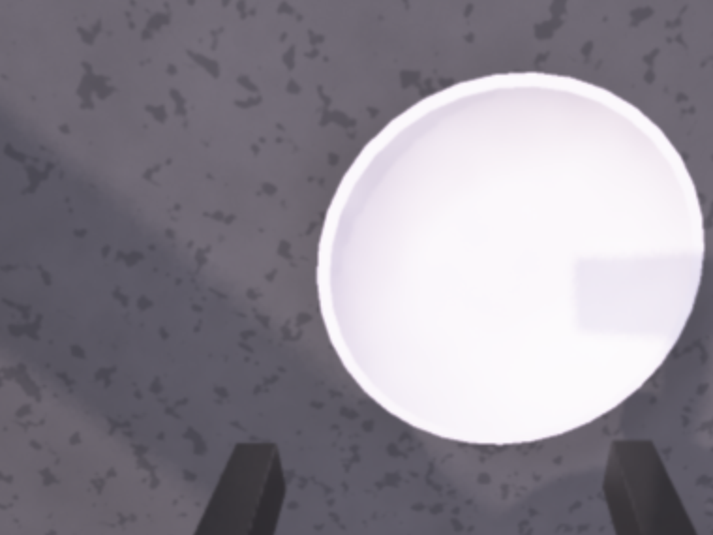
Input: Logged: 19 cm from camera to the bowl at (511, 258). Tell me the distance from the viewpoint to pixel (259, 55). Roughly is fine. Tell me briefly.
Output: It's 18 cm away.
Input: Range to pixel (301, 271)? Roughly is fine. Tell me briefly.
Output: The depth is 20 cm.
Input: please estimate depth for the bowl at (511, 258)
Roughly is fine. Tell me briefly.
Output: It's 19 cm, as stated.
